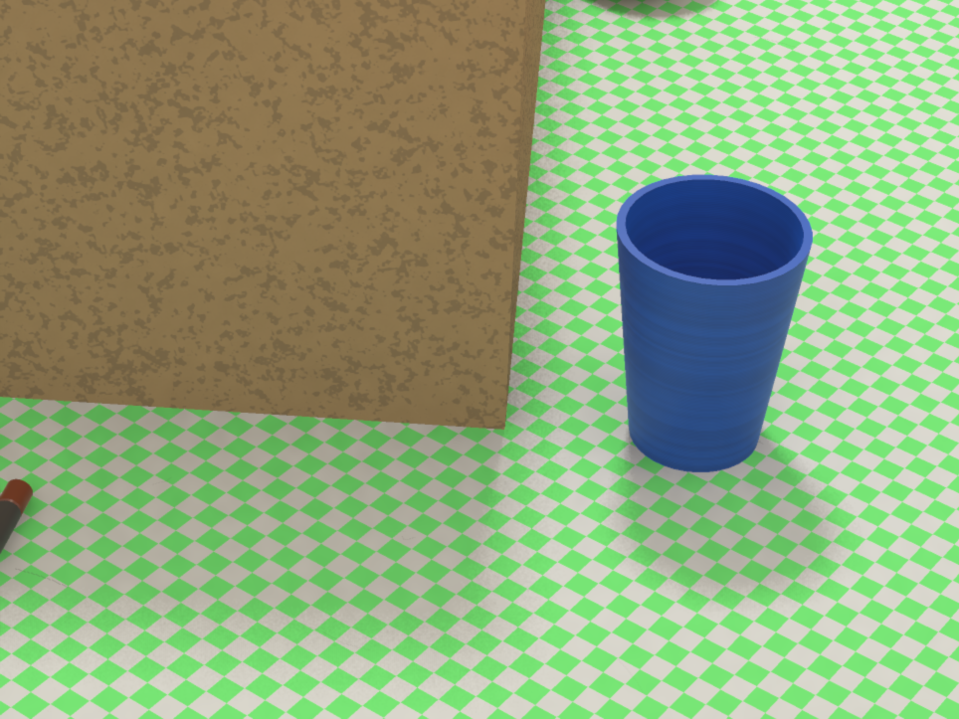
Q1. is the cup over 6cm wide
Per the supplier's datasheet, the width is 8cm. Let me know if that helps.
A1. Yes.

